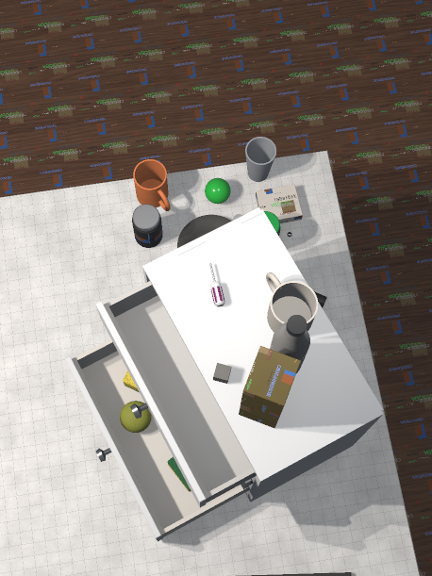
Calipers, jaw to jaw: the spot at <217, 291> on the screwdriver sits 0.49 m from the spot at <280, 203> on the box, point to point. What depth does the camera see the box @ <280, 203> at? The depth is 2.13 m.
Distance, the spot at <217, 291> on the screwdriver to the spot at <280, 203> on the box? It's 0.49 m, as stated.
